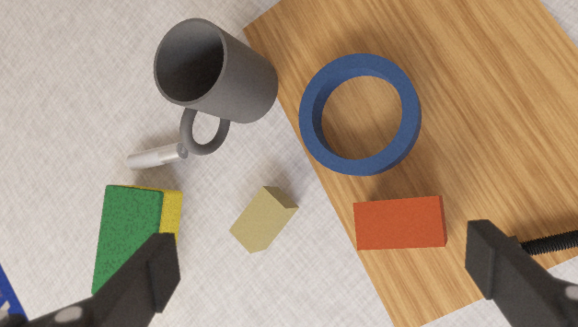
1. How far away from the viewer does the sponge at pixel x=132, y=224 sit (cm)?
39.8 centimeters
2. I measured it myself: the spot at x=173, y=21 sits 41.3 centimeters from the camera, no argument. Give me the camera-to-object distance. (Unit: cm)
41.3 centimeters
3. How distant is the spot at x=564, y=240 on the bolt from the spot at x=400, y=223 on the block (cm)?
10.4 centimeters
